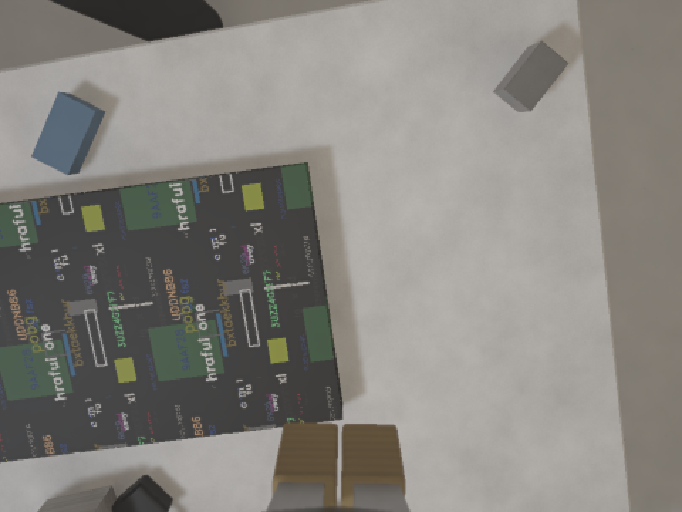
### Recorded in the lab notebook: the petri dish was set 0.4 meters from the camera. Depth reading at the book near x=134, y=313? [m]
About 0.42 meters.

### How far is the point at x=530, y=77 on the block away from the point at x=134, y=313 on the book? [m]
About 0.29 meters.

